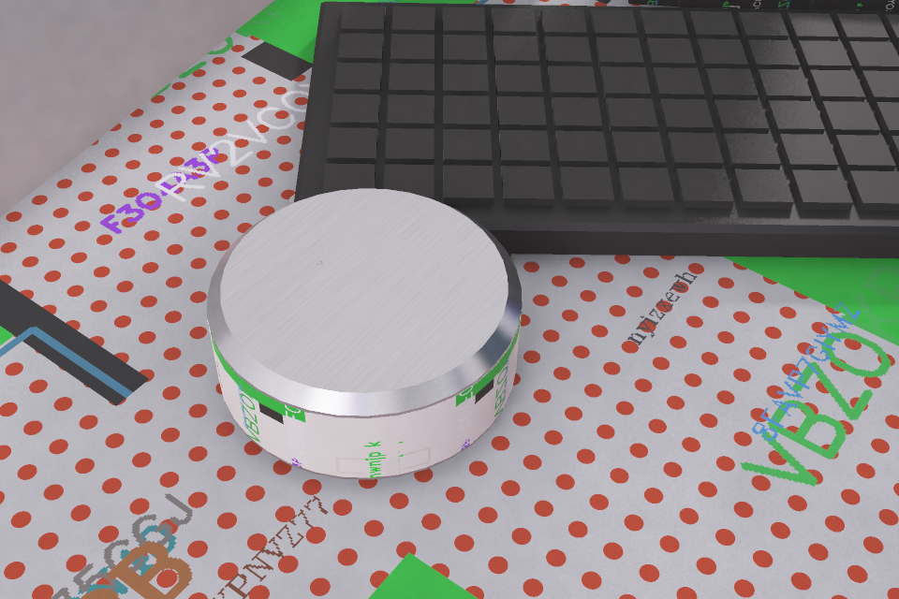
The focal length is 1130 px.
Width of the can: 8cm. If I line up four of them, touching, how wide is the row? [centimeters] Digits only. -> 32
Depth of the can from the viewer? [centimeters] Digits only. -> 28.9
